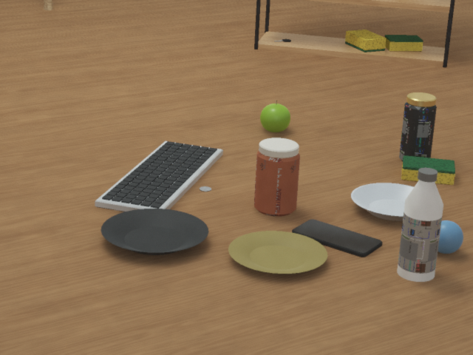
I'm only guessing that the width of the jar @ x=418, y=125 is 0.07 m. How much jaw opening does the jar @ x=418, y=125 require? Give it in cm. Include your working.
Distance ≈ 216.1 cm
Edge pixels: (403, 125), (433, 129)
Apparent size = √((433 - 403)² + (129 - 125)²) = 30 px
Focal length ≈ 1040 px
Physical size = distance · apparent size / focal length = 216.1 · 30 / 1040 = 6.2 cm
